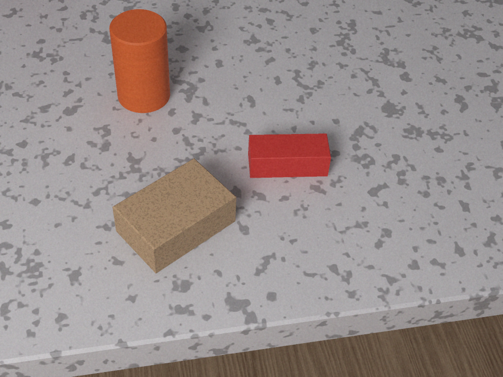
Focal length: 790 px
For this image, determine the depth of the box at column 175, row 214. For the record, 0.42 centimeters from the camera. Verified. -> That 0.42 centimeters doesn't fit this picture. I'd estimate 47.8 centimeters.
